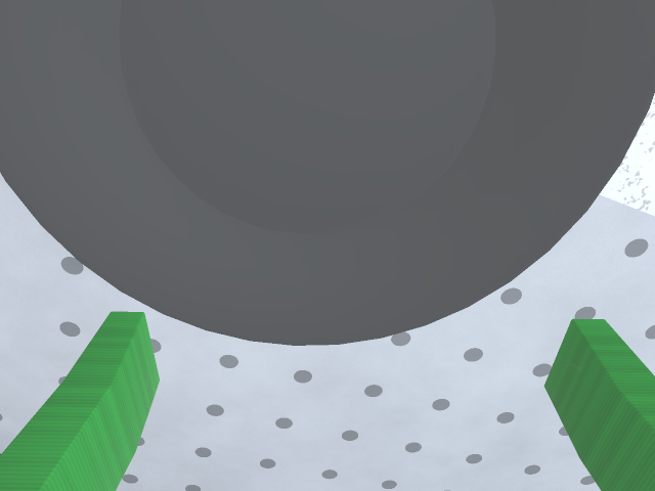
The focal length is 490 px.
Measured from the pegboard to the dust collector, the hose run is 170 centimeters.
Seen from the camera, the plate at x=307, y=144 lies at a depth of 21.5 centimeters.
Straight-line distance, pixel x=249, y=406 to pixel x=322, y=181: 16.6 centimeters.
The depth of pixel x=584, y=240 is 25.2 centimeters.
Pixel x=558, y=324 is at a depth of 28.2 centimeters.
